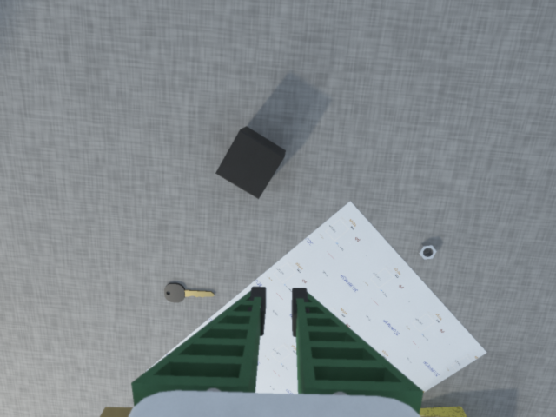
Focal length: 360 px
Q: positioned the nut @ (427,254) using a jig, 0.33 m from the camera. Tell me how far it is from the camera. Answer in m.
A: 0.33
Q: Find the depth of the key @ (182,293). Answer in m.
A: 0.354
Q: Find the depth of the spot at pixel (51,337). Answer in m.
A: 0.381
